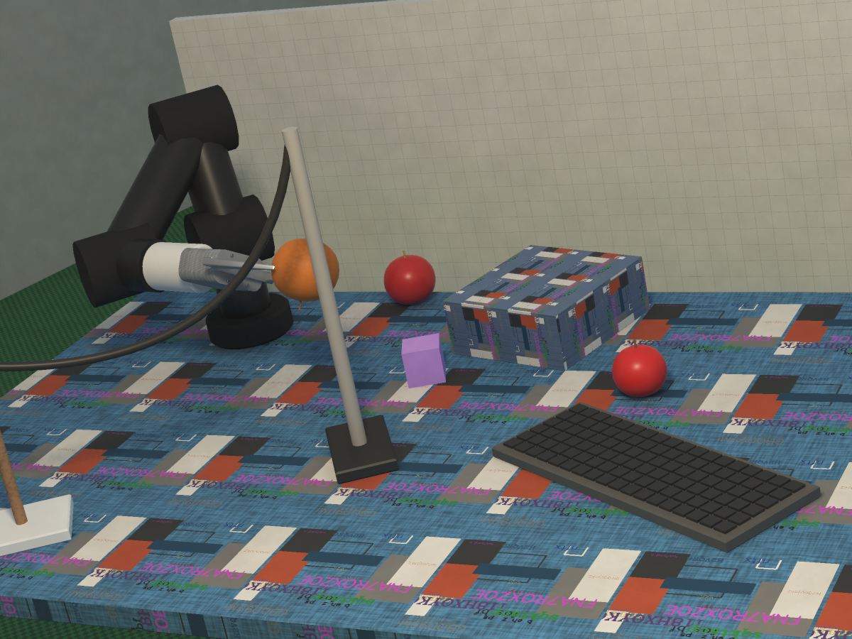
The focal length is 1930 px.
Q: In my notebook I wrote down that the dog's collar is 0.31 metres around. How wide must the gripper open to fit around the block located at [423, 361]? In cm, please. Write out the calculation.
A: Distance ~ 230.3 cm
Endpoints: (403, 364), (443, 357)
Size in the image = sqrt((443 - 403)**2 + (364 - 357)**2) = 41 px
Physical size = distance * size in the image / focal length = 230.3 * 41 / 1930 = 4.9 cm
